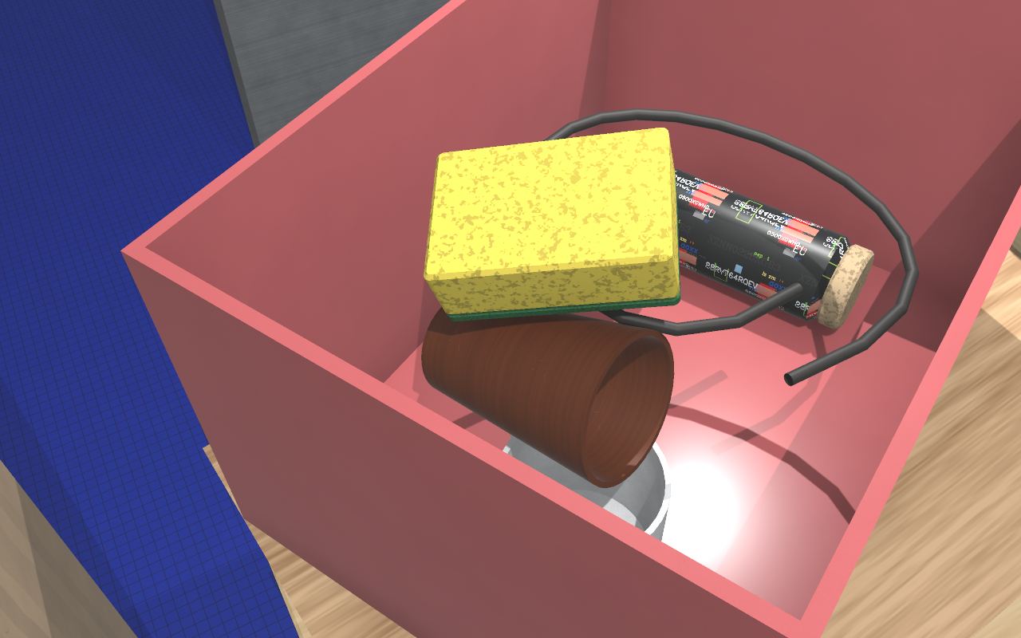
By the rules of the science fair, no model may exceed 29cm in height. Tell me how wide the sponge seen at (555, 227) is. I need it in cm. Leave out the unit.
11.1

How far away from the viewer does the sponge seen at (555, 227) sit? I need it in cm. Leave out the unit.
41.7

